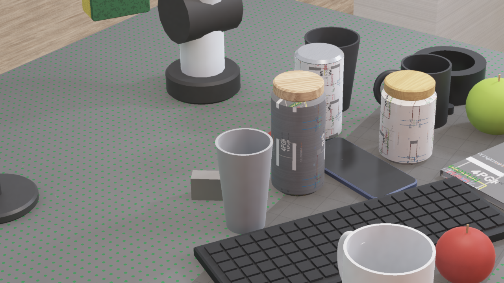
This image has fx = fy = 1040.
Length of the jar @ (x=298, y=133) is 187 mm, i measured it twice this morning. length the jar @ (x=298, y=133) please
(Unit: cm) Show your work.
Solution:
Real span = 18.7 cm, as given
No estimate is needed, so the answer is 18.7 cm.
